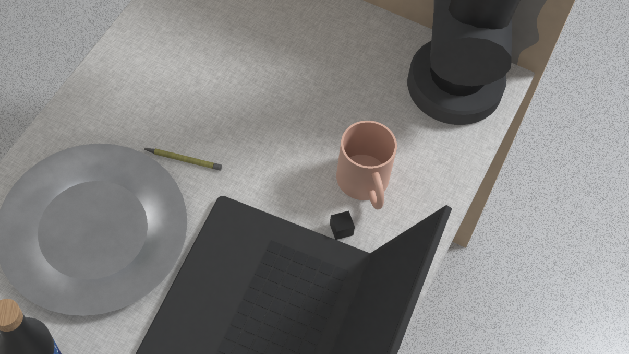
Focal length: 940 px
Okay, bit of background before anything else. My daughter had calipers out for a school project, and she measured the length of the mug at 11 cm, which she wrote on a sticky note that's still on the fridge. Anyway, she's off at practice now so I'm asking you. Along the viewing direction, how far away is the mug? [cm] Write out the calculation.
Actual span ≈ 11.0 cm (given)
Opposite edges: (355, 199), (374, 121)
Apparent span = √((374 - 355)² + (199 - 121)²) = 80 px
Depth = focal length × actual span / apparent span = 940 × 11.0 / 80 = 129.2 cm
